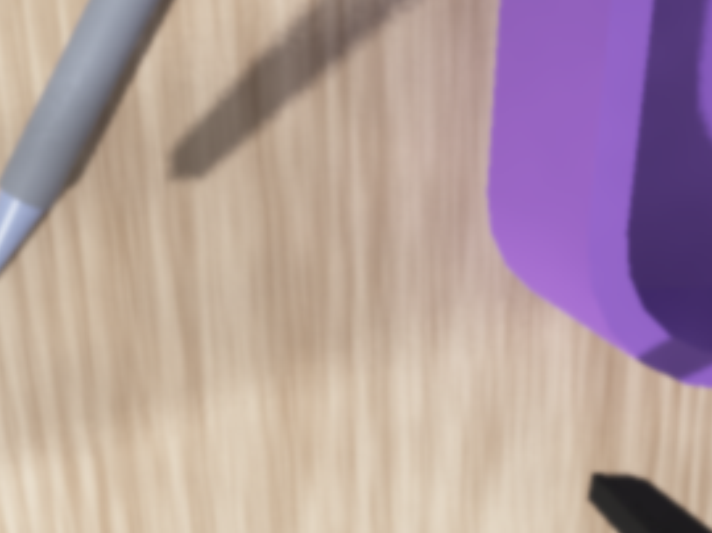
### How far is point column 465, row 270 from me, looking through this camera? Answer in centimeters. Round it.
15 cm

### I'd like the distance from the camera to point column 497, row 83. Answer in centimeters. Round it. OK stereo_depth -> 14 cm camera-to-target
14 cm

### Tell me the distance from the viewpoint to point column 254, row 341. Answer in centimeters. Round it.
15 cm

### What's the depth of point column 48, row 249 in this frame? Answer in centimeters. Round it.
13 cm

